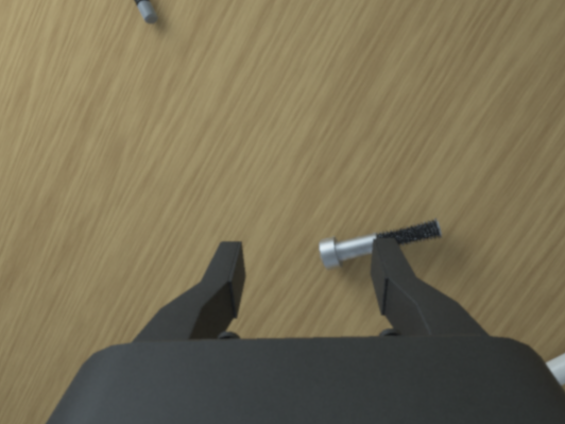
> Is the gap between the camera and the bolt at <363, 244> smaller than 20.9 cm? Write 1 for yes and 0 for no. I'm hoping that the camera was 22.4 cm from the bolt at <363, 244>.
1
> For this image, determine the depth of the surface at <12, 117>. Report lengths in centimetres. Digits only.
24.7
